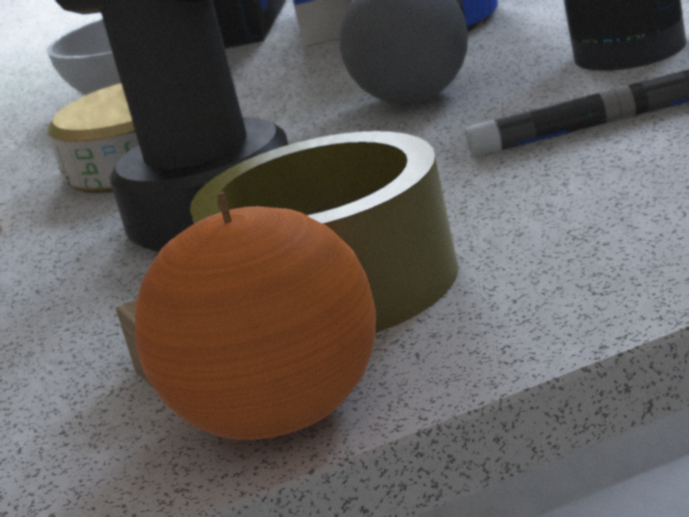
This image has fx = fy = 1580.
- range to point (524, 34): 90 centimeters
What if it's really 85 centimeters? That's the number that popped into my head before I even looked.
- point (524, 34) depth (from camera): 90 centimeters
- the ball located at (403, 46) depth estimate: 79 centimeters
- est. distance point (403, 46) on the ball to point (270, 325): 33 centimeters
